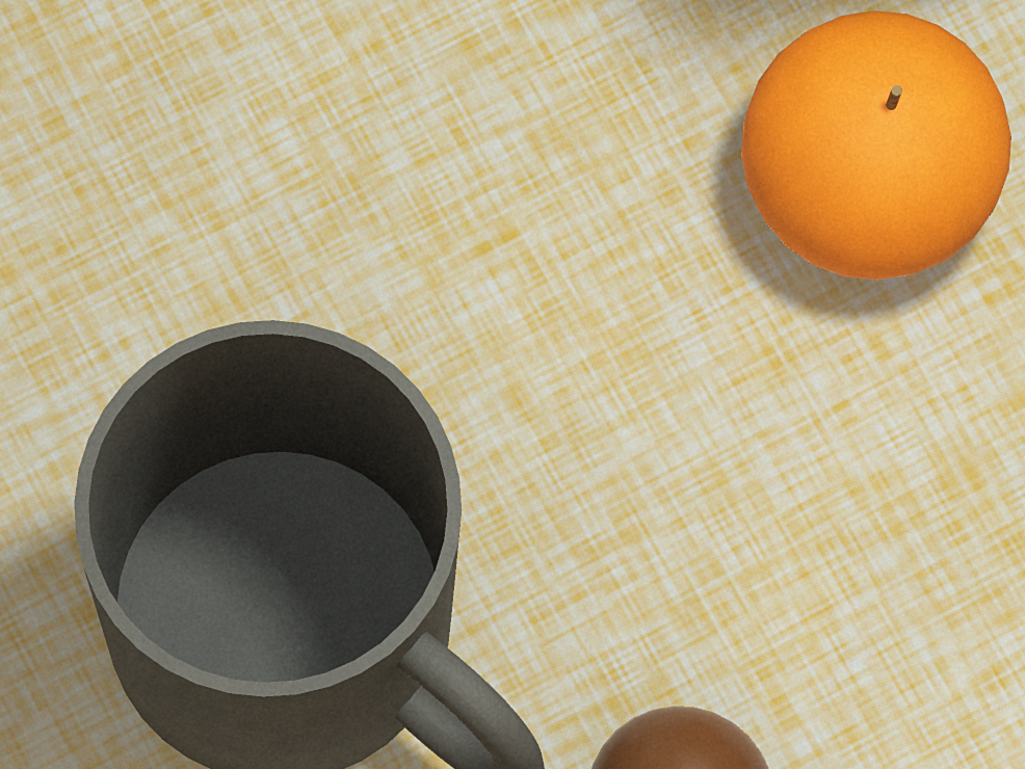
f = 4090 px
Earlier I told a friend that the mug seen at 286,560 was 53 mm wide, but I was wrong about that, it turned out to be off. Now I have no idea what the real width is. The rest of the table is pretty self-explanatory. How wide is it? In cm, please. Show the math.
Depth ~ 86.6 cm
Opposite edges: (105, 639), (458, 535)
Size in pixels = sqrt((458 - 105)**2 + (639 - 535)**2) = 368 px
Real size = depth * size in pixels / focal length = 86.6 * 368 / 4090 = 7.8 cm
